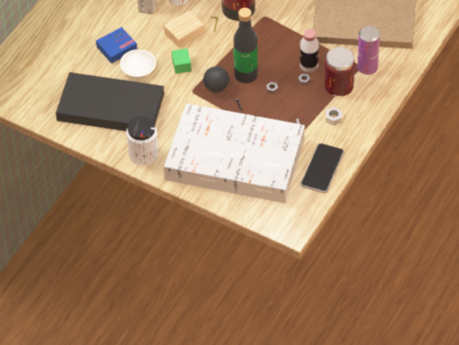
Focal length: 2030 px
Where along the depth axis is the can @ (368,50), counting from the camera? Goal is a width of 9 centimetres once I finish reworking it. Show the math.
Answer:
Physical size ≈ 5.2 cm
Endpoints: (357, 49), (378, 50)
Size in pixels = sqrt((378 - 357)^2 + (50 - 49)^2) = 21 px
Distance from the camera = focal length * physical size / size in pixels = 2030 * 5.2 / 21 = 502.7 cm
